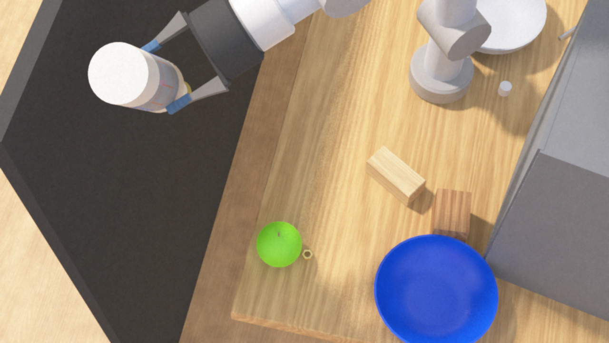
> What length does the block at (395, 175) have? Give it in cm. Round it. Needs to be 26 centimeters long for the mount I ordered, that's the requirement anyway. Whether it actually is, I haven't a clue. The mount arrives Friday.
8
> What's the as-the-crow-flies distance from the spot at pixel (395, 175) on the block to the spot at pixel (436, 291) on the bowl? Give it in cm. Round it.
17
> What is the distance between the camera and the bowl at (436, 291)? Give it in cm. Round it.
121
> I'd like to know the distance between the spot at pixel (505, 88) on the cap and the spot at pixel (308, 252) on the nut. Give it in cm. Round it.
39
